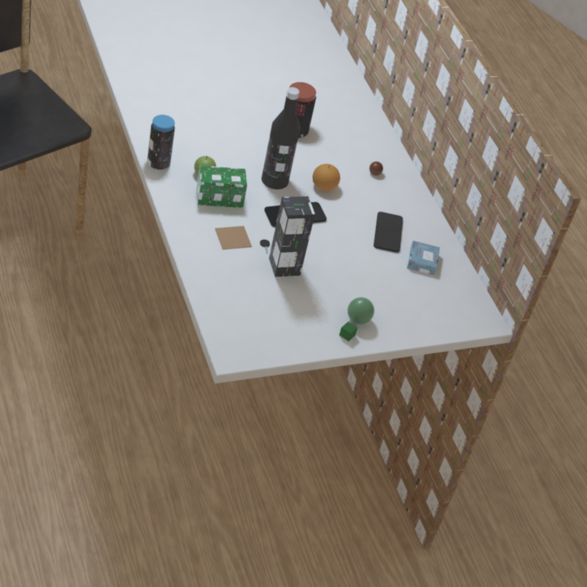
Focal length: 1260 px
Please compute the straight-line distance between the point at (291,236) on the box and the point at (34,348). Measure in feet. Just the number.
4.5
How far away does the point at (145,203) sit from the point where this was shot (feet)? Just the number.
15.5
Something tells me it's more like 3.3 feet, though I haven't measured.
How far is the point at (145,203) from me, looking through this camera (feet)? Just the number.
15.5
